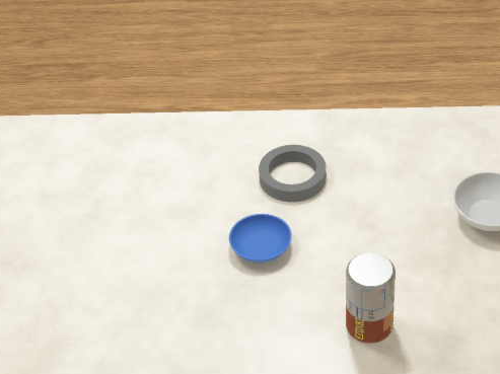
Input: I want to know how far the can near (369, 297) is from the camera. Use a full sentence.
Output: The range from the camera to the can near (369, 297) is 1.47 m.
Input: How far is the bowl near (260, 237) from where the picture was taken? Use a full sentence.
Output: The scene depth at the bowl near (260, 237) is 1.69 m.
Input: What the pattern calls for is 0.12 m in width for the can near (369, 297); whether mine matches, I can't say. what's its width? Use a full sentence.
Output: Measured across, the can near (369, 297) comes to 0.06 m.
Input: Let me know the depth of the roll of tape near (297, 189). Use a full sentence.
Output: The z-distance from the camera to the roll of tape near (297, 189) is 1.74 m.
